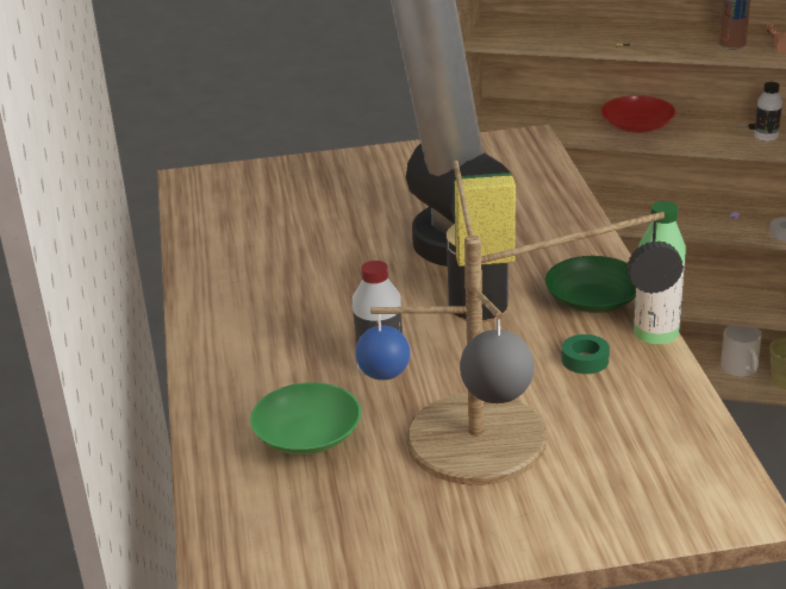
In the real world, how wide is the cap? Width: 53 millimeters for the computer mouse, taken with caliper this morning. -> 54 millimeters
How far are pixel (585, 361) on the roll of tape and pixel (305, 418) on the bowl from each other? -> 327 millimeters
